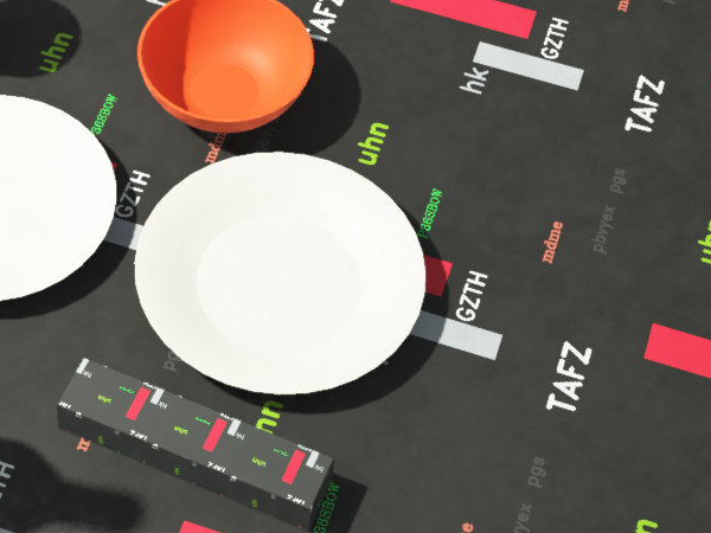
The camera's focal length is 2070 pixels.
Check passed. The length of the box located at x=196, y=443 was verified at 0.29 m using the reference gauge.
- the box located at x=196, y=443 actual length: 0.29 m
